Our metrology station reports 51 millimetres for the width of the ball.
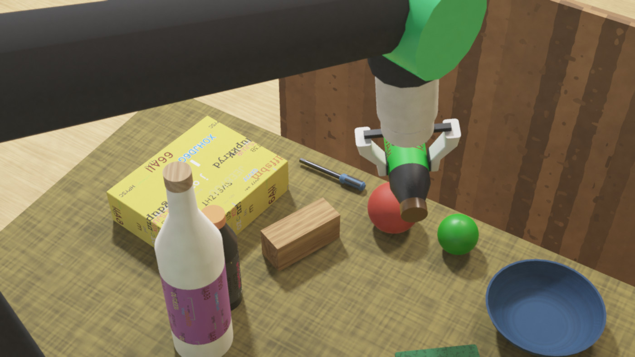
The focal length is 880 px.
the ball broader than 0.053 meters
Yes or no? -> No
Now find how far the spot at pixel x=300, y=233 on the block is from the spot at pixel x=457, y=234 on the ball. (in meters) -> About 0.195 meters
